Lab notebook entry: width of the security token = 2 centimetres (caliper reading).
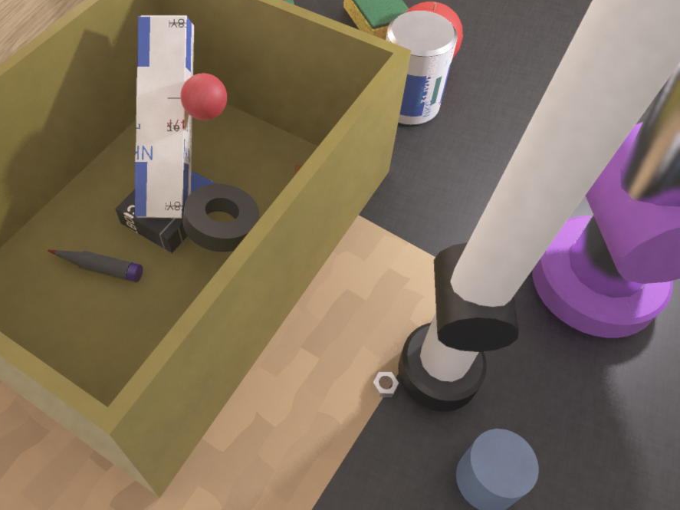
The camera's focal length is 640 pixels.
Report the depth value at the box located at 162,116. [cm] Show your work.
True span ≈ 5.2 cm
Endpoints: (137, 116), (192, 117)
Apparent span = √((192 − 137)² + (117 − 116)²) = 55 px
Depth = focal length × true span ÷ apparent span = 640 × 5.2 ÷ 55 = 60.5 cm
